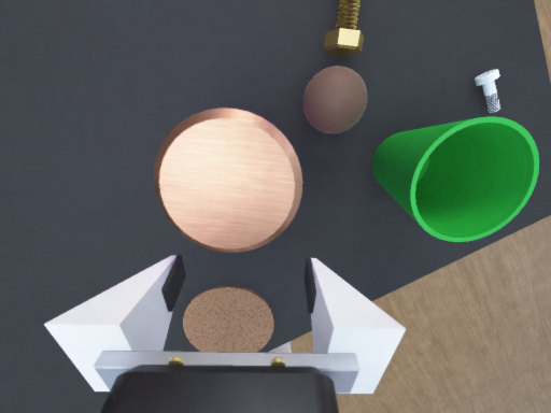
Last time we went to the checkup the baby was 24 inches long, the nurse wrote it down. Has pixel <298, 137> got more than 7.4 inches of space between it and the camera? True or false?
True.

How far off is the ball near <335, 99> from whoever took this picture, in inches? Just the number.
6.7

